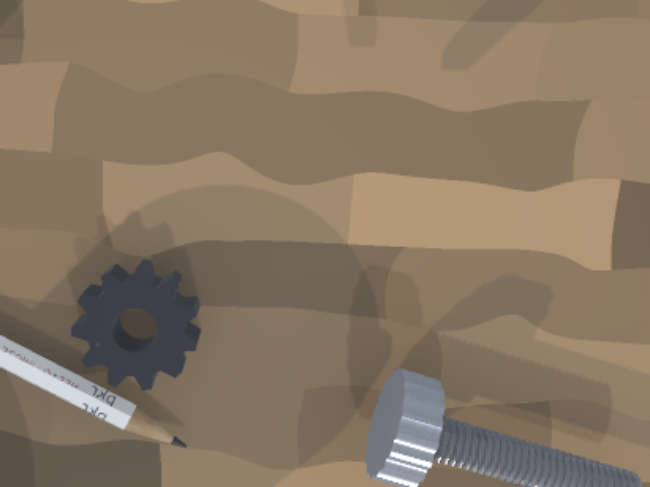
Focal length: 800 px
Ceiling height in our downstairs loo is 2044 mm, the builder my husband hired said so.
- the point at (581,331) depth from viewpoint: 219 mm
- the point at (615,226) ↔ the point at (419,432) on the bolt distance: 76 mm
